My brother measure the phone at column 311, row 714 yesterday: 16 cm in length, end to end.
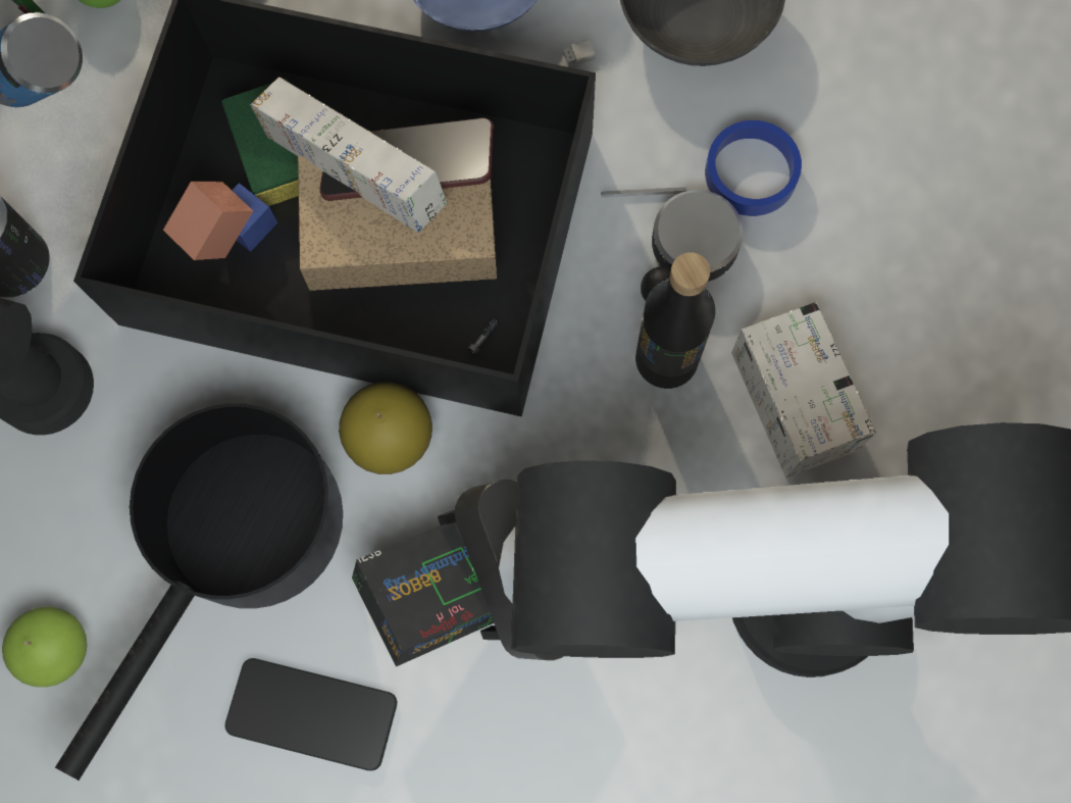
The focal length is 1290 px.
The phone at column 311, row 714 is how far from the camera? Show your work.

Real size = 16.0 cm (as stated)
Edge pixels: (234, 694), (389, 734)
Size in pixels = sqrt((389 - 234)^2 + (734 - 694)^2) = 160 px
Distance = focal length * real size / size in pixels = 1290 * 16.0 / 160 = 129.0 cm
